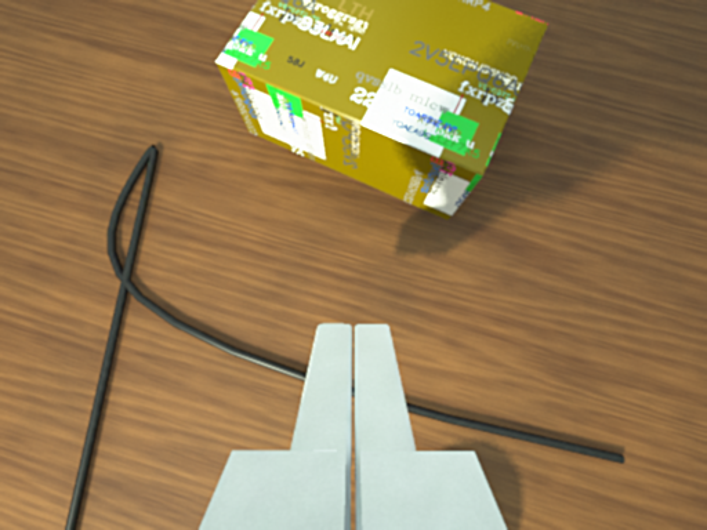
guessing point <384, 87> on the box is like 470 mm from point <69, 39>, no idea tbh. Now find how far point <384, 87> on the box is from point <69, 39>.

That's roughly 230 mm.

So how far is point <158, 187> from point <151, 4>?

Approximately 139 mm.

